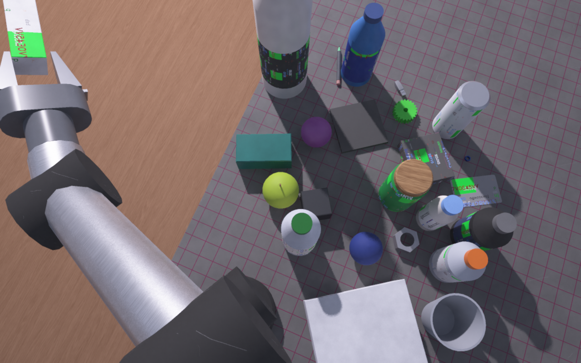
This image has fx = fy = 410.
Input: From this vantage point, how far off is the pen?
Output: That's 0.821 m.
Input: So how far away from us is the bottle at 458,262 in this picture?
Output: Depth: 0.622 m.
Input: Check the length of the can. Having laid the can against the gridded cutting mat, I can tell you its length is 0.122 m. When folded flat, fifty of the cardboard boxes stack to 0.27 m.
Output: You said it's 0.122 m.
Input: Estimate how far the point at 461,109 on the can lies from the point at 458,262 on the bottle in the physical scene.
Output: 0.249 m
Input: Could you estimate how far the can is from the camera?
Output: The camera is 0.674 m from the can.
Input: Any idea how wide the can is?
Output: 0.051 m wide.
